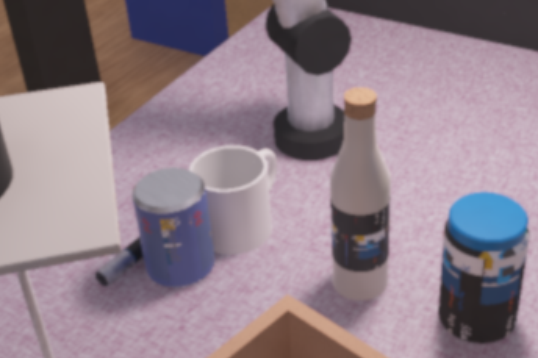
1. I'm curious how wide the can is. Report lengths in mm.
about 70 mm
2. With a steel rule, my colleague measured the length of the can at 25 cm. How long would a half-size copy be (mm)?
125 mm
